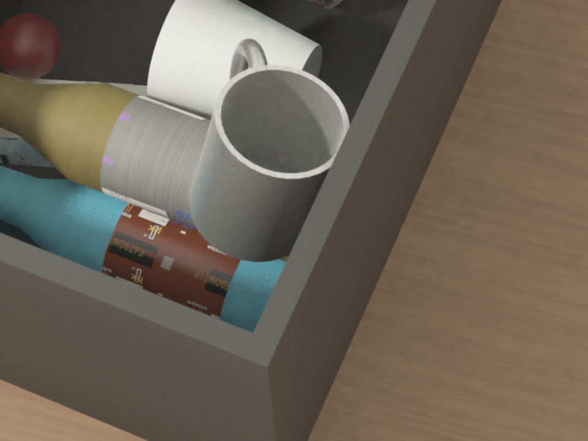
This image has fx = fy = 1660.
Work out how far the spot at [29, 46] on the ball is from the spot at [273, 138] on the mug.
19.1 cm.
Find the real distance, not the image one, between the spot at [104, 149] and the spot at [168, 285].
8.6 cm.
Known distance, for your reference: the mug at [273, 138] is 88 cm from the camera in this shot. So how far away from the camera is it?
88 cm.
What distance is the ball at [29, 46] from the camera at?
98.5 cm.
